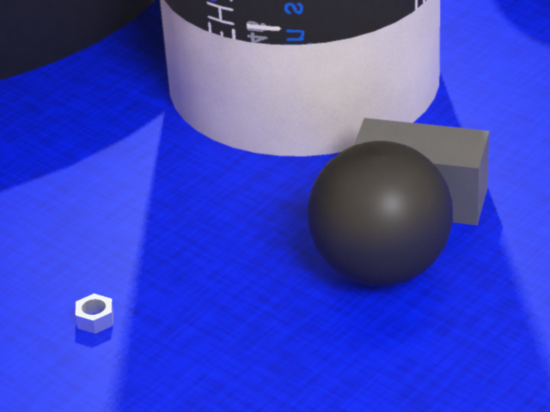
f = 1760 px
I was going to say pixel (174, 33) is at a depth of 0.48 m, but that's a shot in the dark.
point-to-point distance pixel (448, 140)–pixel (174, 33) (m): 0.094
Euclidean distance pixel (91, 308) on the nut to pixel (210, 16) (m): 0.096
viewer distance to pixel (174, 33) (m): 0.539
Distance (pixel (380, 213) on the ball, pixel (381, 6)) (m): 0.081
